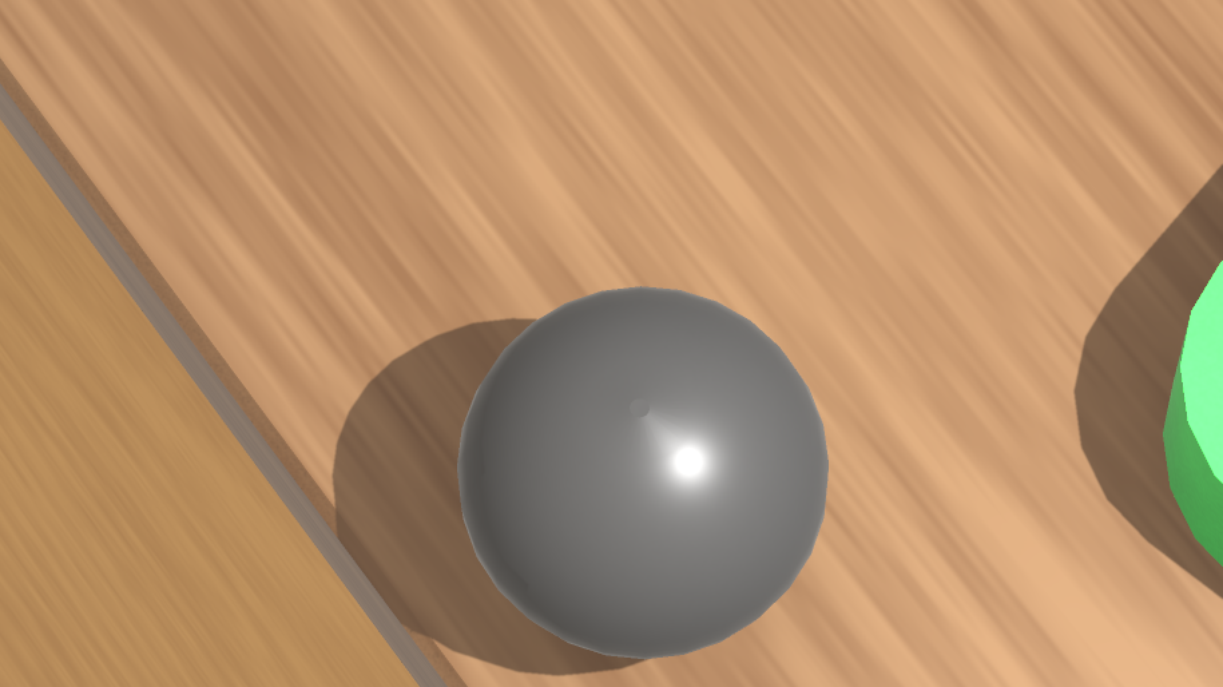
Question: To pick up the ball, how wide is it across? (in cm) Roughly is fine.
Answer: 5 cm

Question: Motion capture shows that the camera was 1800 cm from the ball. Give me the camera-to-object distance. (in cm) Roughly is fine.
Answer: Roughly 59 cm. The 1800 cm figure must have the wrong number or unit.

